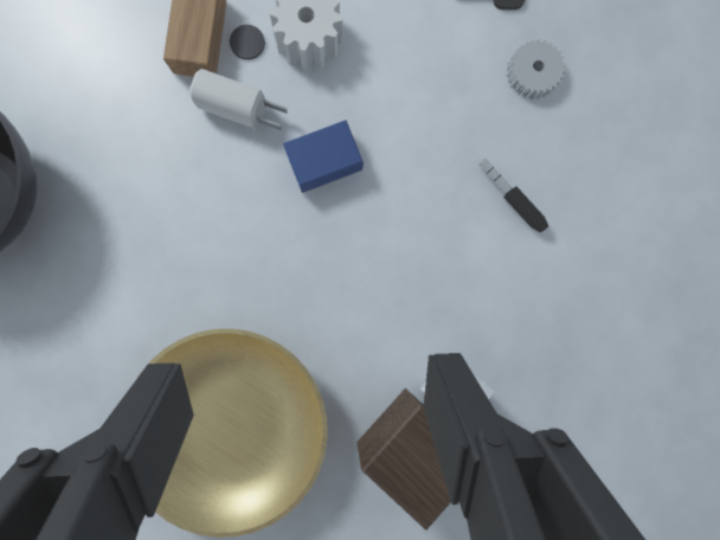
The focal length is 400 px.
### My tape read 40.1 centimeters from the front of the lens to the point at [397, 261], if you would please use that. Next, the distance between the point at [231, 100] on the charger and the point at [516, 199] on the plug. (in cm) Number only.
28.7

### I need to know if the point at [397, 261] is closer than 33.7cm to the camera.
no

